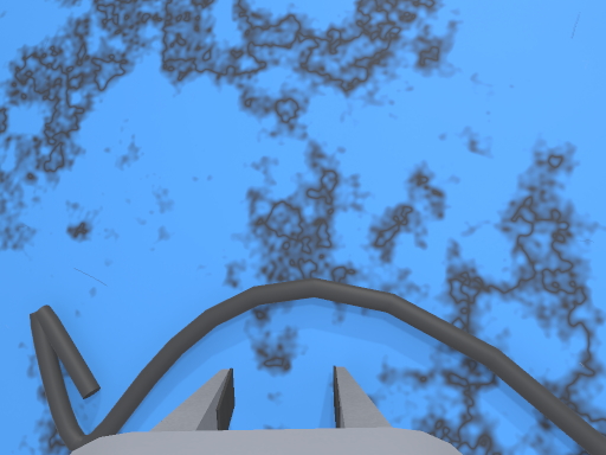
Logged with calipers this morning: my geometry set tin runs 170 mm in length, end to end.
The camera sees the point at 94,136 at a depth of 176 mm.
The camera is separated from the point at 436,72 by 157 mm.
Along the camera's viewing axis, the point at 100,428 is 154 mm out.
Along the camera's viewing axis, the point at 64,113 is 179 mm out.
